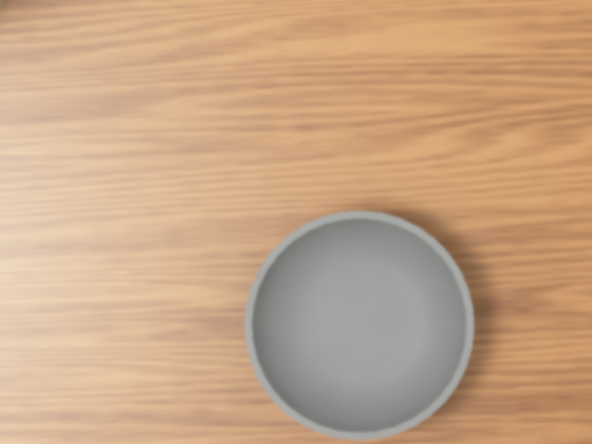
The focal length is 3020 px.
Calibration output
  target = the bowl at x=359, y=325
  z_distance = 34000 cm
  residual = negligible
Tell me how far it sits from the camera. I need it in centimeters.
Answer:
It looks closer to 122 cm, so I'd double-check that 34000 cm.
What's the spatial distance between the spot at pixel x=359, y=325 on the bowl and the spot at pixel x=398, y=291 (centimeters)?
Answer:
2 cm
